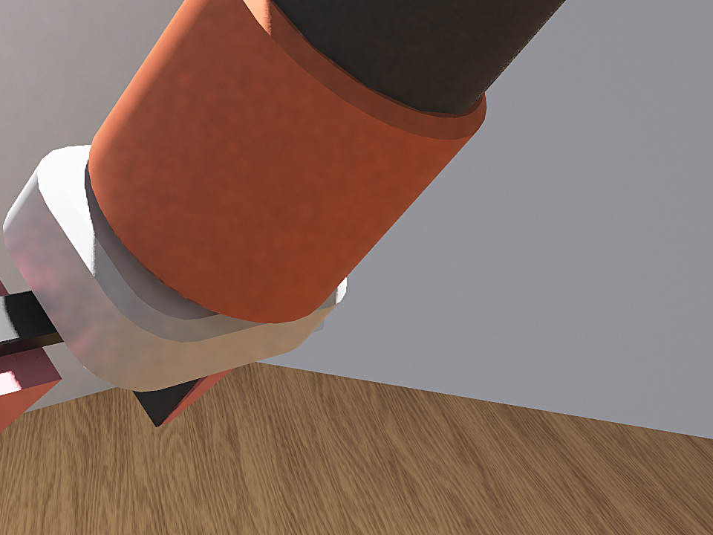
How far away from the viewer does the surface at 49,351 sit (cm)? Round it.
341 centimeters.
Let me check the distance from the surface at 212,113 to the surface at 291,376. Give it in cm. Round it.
398 centimeters.
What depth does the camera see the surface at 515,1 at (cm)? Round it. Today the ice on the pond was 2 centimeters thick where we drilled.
23 centimeters.
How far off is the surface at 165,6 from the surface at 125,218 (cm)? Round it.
319 centimeters.
